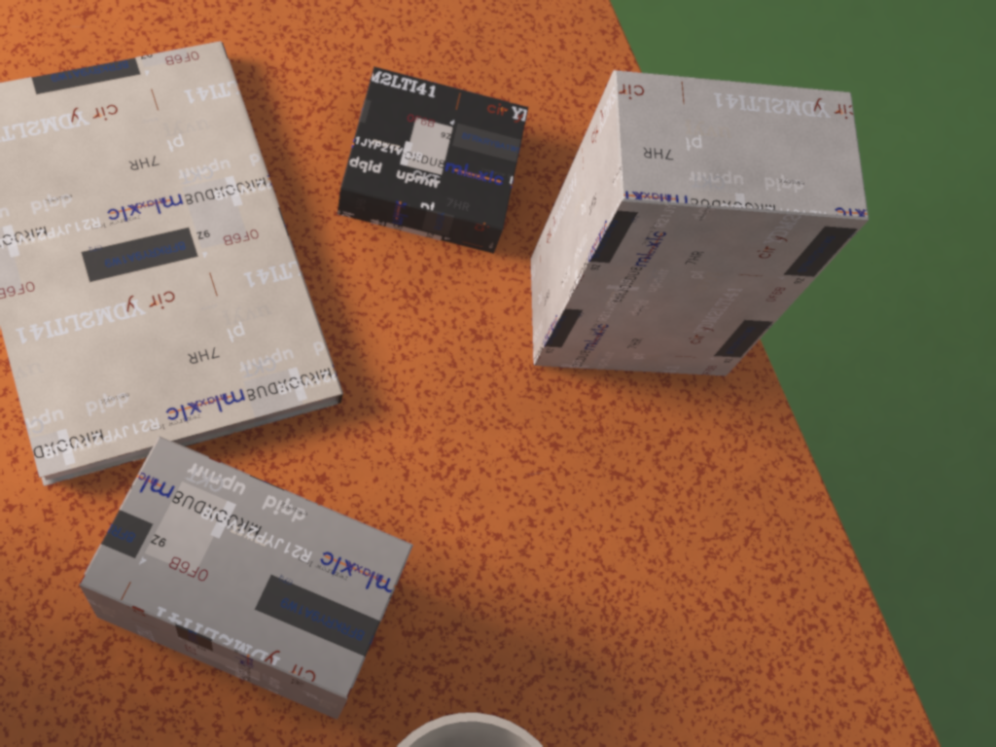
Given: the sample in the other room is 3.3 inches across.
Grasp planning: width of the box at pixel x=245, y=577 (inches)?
4.6
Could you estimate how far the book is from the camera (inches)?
24.5
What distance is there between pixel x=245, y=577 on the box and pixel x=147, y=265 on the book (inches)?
7.2
